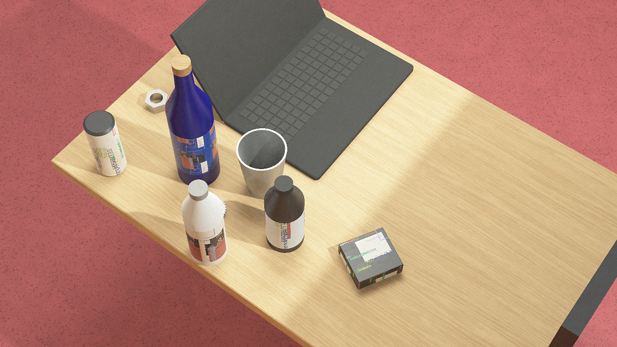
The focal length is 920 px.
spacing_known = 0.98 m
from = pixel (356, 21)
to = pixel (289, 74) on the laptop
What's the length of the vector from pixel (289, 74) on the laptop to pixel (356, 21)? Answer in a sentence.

The 3D distance between pixel (289, 74) on the laptop and pixel (356, 21) comes to 0.98 m.

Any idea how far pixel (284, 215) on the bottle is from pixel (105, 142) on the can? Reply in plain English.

Straight-line distance, pixel (284, 215) on the bottle to pixel (105, 142) on the can: 0.34 m.

